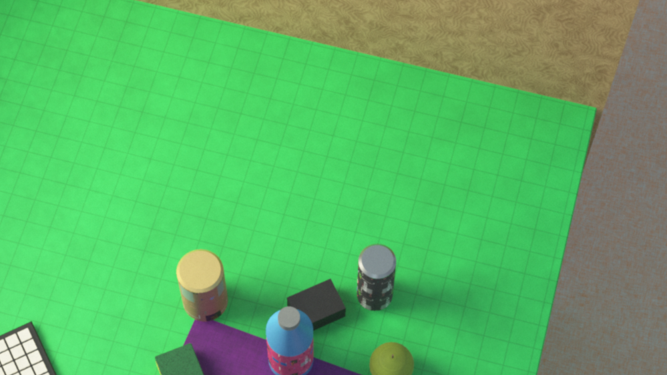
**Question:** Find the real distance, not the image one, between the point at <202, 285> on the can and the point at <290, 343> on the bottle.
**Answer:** Straight-line distance, the point at <202, 285> on the can to the point at <290, 343> on the bottle: 15 centimeters.

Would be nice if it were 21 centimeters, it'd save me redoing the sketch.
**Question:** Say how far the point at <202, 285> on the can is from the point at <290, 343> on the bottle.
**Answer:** The direct distance between the point at <202, 285> on the can and the point at <290, 343> on the bottle works out to 15 centimeters.

